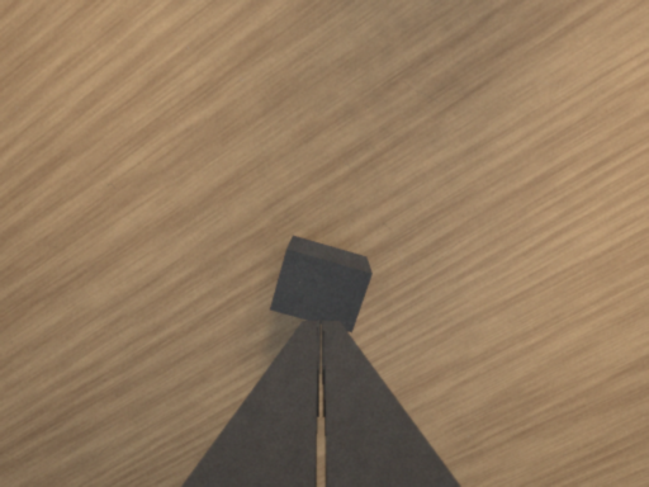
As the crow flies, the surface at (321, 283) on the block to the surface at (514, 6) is 15.6 cm.
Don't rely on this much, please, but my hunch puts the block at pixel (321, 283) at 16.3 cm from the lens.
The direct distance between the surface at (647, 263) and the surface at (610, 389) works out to 8 cm.
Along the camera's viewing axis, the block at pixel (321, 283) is 16.9 cm out.
